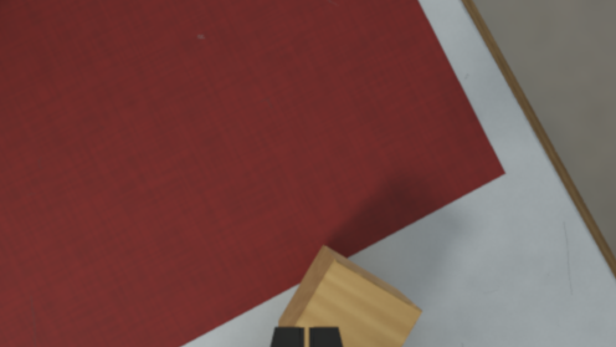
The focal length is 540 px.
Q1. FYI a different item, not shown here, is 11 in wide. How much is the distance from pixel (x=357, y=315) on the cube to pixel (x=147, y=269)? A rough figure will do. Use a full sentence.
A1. Pixel (x=357, y=315) on the cube and pixel (x=147, y=269) are 3 in apart.

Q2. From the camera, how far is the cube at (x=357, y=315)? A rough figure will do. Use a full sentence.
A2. The cube at (x=357, y=315) is at a depth of 7 in.

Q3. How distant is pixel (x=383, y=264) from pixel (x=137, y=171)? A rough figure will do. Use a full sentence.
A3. The direct distance between pixel (x=137, y=171) and pixel (x=383, y=264) works out to 4 in.

